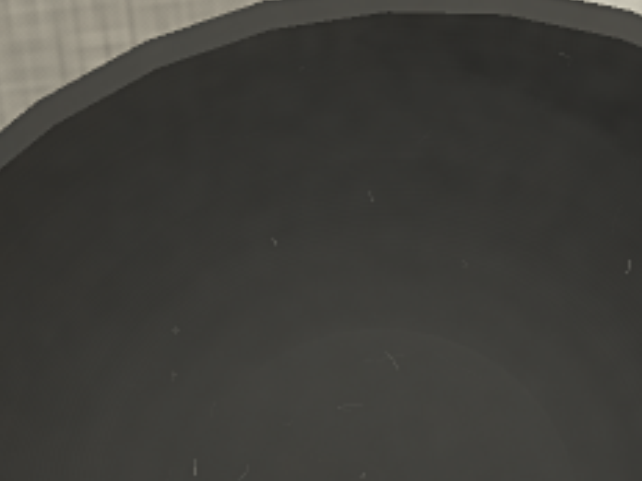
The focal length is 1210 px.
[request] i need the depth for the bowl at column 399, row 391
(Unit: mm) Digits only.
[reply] 172
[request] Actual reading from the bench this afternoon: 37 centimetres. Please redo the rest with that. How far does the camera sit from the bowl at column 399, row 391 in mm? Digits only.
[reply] 370
